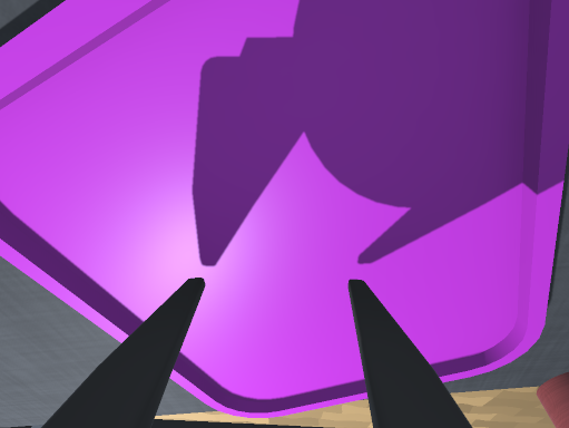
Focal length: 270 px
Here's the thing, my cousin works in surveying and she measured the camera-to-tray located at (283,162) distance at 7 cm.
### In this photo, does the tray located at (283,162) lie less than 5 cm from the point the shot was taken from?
No.

